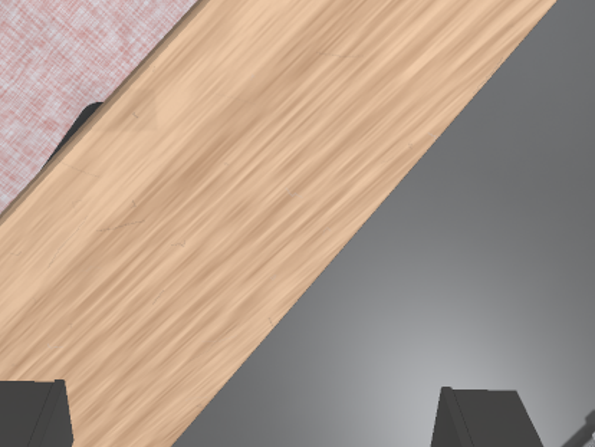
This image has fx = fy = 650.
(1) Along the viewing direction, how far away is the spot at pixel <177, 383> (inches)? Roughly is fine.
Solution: approximately 12 inches
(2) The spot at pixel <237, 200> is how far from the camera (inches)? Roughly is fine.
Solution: approximately 11 inches
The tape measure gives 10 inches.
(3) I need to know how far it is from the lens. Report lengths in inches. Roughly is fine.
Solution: 10 inches
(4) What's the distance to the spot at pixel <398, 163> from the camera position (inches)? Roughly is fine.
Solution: approximately 10 inches
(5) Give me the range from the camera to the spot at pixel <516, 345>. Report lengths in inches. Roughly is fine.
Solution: approximately 12 inches
